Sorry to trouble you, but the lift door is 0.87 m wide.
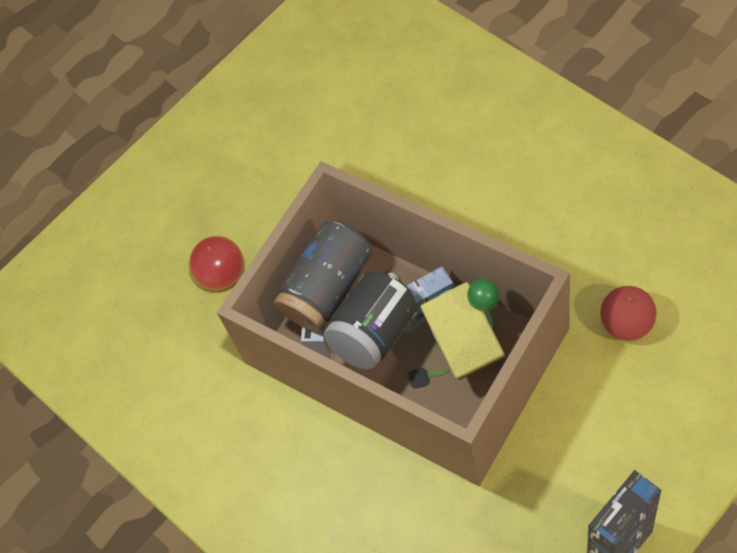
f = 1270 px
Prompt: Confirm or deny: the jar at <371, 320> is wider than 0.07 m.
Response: Yep.

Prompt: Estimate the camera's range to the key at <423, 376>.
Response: 1.75 m.

